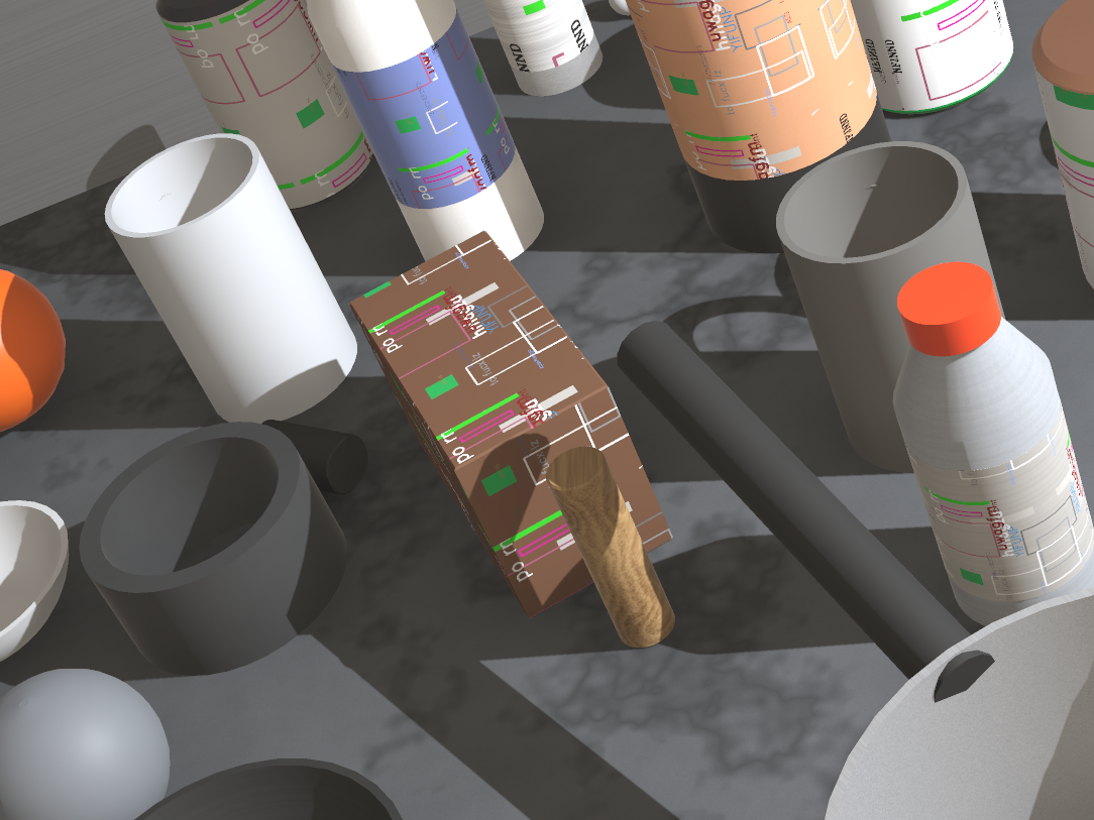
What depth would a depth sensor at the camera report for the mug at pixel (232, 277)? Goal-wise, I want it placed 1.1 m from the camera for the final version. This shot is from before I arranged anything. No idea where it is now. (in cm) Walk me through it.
Physical size ~ 12.9 cm
Endpoints: (163, 150), (301, 412)
Size in pixels = sqrt((301 - 163)**2 + (412 - 150)**2) = 296 px
Focal length ~ 2190 px
Distance = focal length * physical size / size in pixels = 2190 * 12.9 / 296 = 95.4 cm
